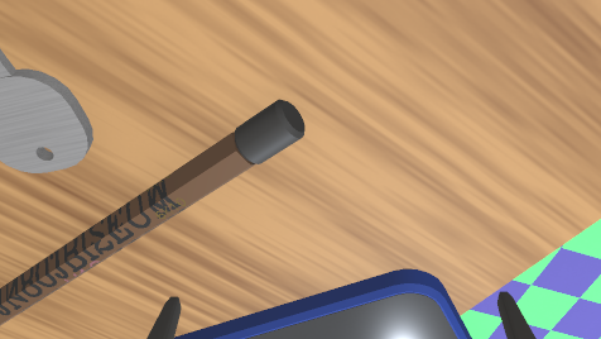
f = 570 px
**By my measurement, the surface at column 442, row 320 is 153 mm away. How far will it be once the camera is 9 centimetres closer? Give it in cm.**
6.3

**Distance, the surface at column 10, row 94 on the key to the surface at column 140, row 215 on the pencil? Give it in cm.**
3.8

